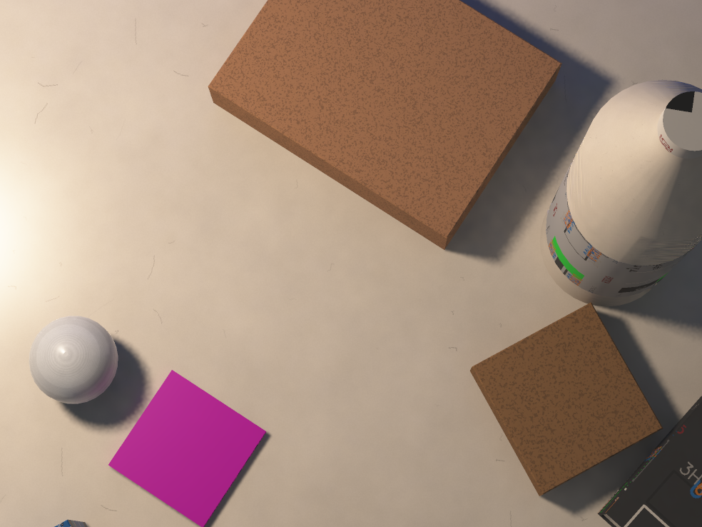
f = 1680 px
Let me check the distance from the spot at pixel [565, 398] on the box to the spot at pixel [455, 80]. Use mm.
220
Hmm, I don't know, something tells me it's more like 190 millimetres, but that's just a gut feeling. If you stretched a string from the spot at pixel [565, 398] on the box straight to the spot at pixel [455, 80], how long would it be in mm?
220
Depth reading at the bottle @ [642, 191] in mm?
866
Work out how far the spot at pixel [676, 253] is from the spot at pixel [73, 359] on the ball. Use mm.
382
